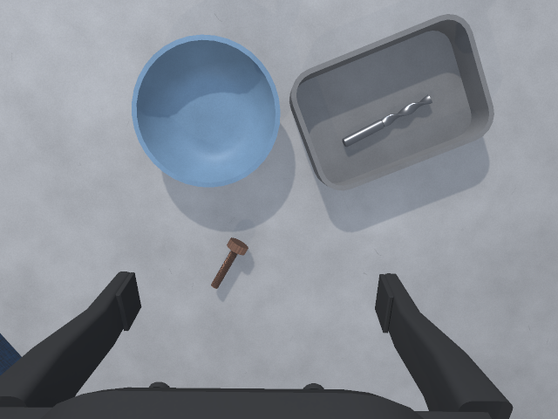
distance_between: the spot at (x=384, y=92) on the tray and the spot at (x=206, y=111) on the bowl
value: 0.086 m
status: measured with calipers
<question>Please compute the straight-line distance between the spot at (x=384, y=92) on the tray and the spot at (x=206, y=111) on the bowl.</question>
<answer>0.086 m.</answer>
